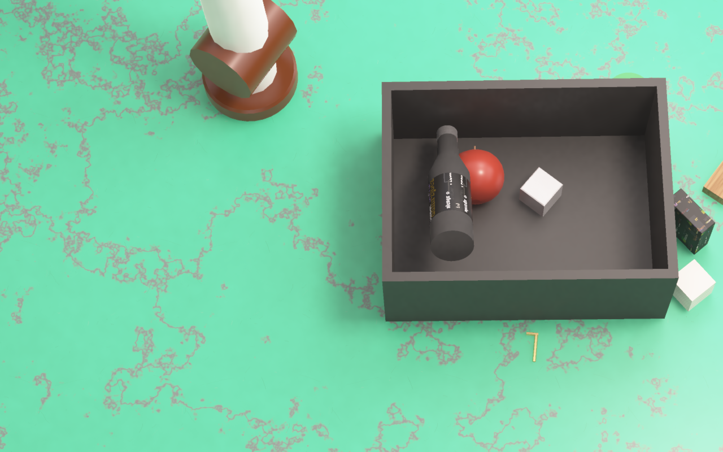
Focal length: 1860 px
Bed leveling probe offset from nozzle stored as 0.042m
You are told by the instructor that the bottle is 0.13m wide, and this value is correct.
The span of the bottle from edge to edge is 0.13m.
